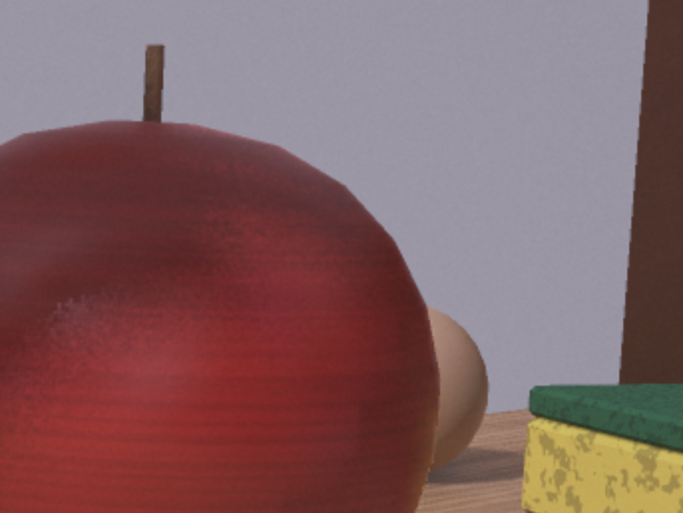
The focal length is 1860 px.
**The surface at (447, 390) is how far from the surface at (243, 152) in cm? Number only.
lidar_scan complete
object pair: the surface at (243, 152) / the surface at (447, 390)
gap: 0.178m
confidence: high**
17.8

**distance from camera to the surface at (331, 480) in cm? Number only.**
22.1

